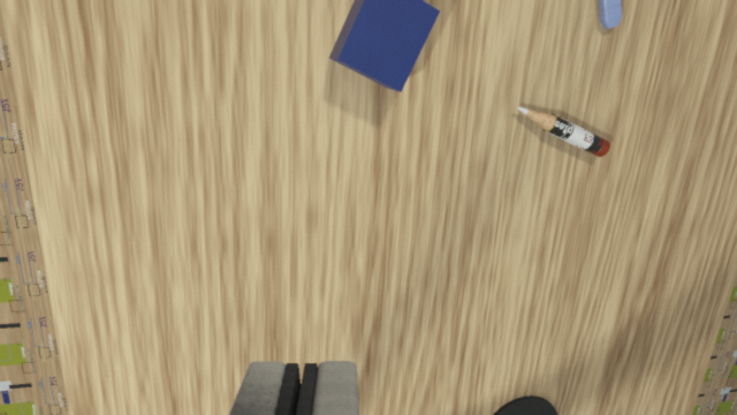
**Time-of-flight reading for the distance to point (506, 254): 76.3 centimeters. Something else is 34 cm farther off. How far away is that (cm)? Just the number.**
110.3

